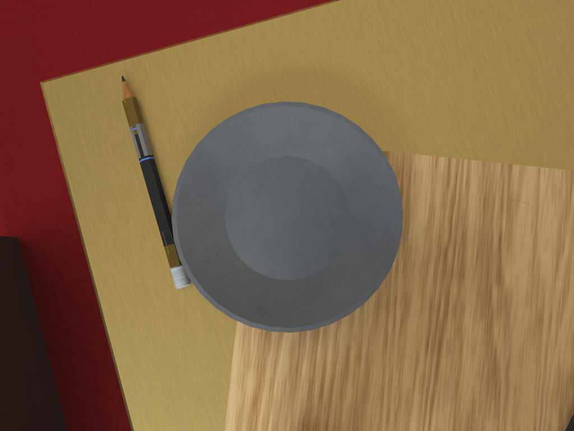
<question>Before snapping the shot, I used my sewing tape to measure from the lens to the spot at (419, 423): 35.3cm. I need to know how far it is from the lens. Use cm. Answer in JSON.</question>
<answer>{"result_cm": 35.3}</answer>
